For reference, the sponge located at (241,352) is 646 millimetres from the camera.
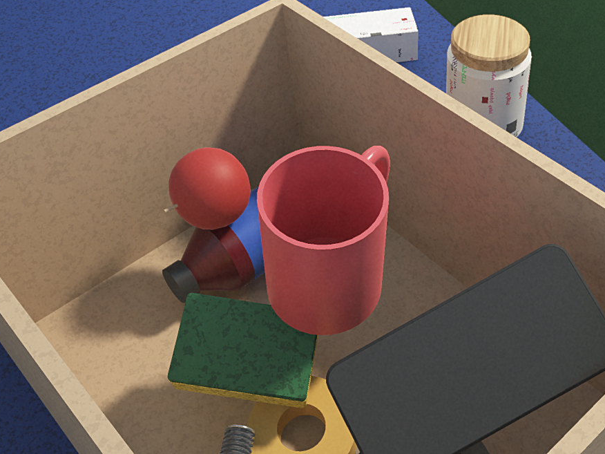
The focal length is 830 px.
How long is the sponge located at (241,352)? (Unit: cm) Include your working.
Distance from the camera = 64.6 cm (your figure)
Opposite edges: (176, 339), (312, 360)
Size in pixels = √((312 − 176)² + (360 − 339)²) = 138 px
Real size = distance from the camera × size in pixels / focal length = 64.6 × 138 / 830 = 10.7 cm
